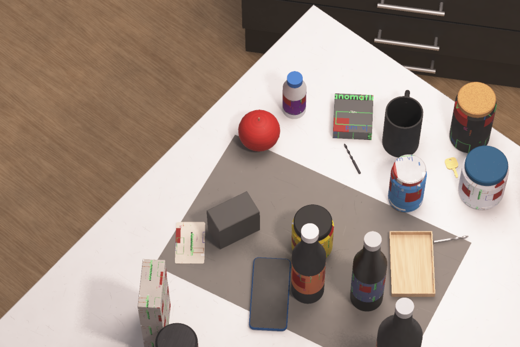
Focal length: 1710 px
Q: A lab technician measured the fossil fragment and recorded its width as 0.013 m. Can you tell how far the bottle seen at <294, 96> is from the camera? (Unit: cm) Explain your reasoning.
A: True span ≈ 4.4 cm
Endpoints: (283, 94), (306, 95)
Span in pixels = √((306 − 283)² + (95 − 94)²) = 23 px
Depth = focal length × true span ÷ span in pixels = 1710 × 4.4 ÷ 23 = 327.1 cm
